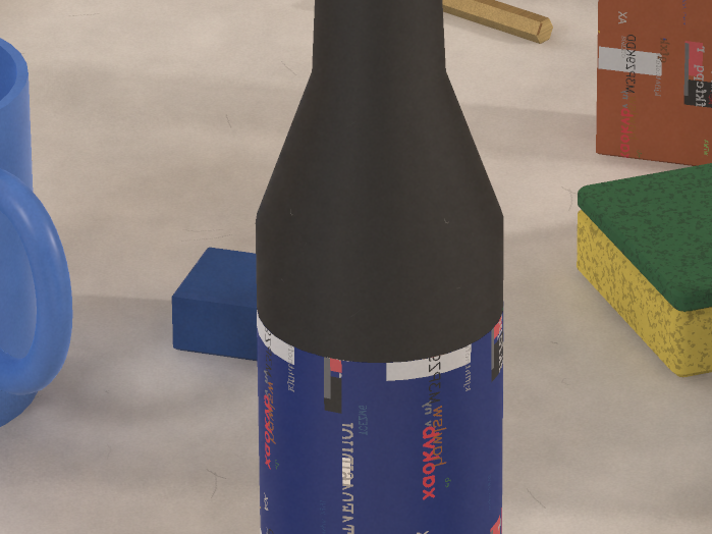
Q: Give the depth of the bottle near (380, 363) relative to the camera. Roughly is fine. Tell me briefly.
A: The bottle near (380, 363) sits 4 ft from the camera.
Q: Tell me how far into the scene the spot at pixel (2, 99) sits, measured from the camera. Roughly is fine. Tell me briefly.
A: In camera coordinates, the spot at pixel (2, 99) has a depth of 5 ft.
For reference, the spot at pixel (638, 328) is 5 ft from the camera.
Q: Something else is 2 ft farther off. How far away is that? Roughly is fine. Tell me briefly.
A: That would be 7 ft.
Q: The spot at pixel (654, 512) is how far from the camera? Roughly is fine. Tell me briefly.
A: The distance between the lens and the spot at pixel (654, 512) is 5 ft.
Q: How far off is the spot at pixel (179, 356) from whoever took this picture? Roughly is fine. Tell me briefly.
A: In camera coordinates, the spot at pixel (179, 356) has a depth of 5 ft.
